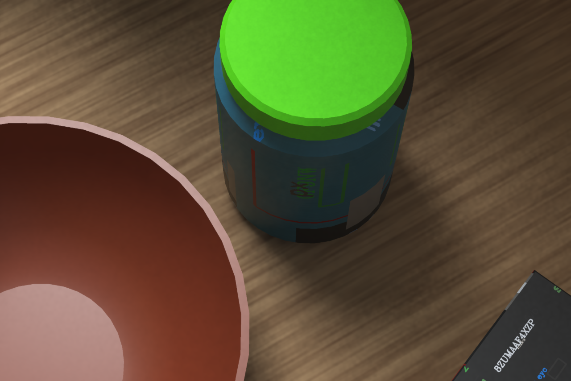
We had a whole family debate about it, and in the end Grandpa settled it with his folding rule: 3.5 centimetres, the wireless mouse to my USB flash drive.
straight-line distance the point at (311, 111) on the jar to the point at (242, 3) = 5 centimetres
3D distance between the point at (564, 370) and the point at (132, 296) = 17 centimetres
